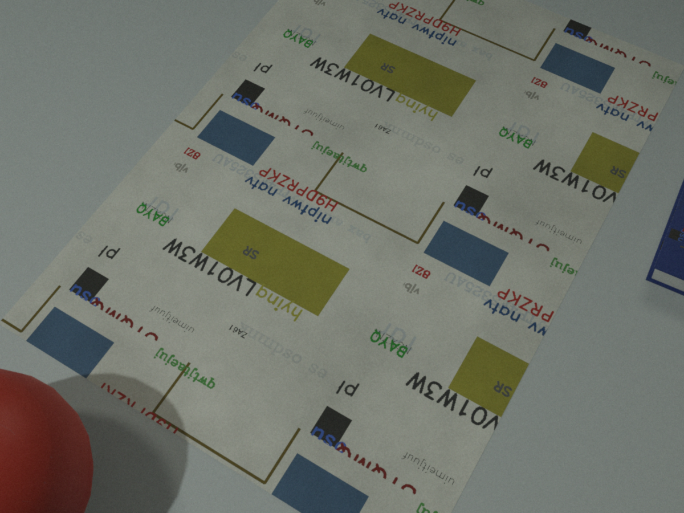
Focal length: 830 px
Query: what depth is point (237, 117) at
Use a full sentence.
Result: The distance between the lens and point (237, 117) is 420 millimeters.
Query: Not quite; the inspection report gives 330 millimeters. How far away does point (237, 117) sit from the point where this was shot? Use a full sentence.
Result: Along the camera's viewing axis, point (237, 117) is 330 millimeters out.
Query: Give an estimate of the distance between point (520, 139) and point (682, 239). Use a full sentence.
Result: A string stretched from point (520, 139) to point (682, 239) would measure 72 millimeters.
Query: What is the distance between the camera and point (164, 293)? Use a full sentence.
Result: Point (164, 293) is at a depth of 293 millimeters.
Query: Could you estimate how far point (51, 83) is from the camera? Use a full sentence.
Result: Seen from the camera, point (51, 83) lies at a depth of 339 millimeters.
